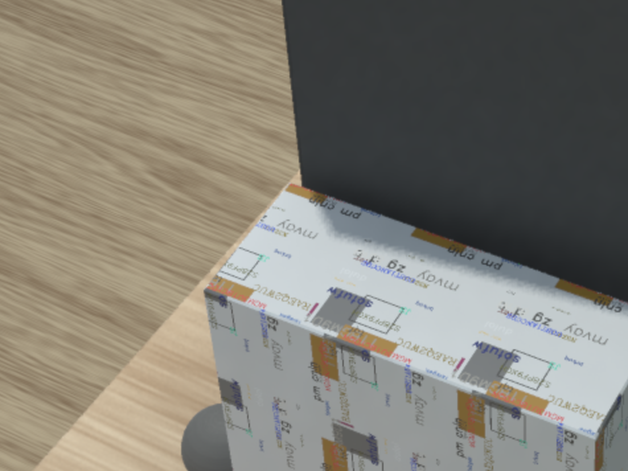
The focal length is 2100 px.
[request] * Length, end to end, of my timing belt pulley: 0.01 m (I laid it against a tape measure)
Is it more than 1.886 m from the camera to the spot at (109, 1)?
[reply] Yes.
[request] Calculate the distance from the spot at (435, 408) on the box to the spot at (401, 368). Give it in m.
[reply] 0.02 m.
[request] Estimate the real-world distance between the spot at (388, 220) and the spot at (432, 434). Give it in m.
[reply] 0.084 m.
